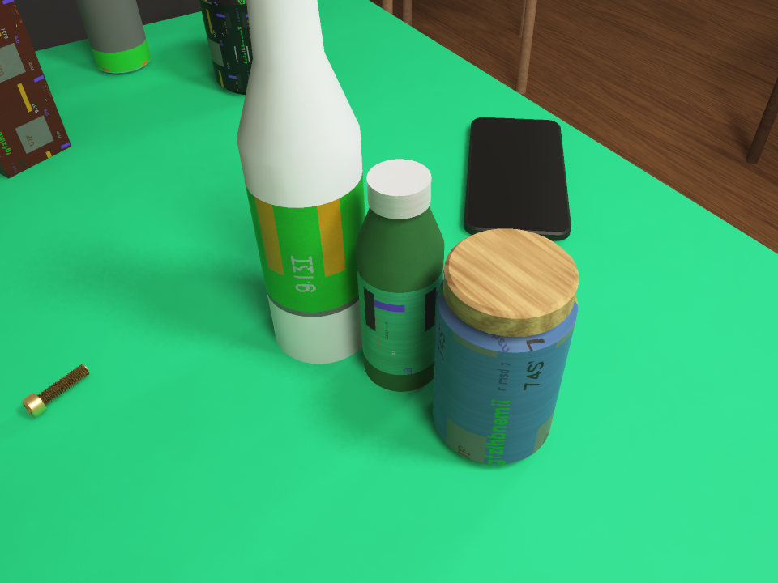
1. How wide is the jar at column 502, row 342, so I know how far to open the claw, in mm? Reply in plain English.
I'd say 60mm.
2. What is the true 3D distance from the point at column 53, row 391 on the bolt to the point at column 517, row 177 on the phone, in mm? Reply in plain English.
Around 351mm.
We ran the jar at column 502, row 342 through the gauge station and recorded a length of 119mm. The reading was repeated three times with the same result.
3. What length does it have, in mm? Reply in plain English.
119mm end to end.
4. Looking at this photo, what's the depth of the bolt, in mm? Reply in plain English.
390mm from the camera.
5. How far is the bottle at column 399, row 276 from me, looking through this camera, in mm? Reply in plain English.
That's 333mm.
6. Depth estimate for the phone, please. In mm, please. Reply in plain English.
531mm from the camera.
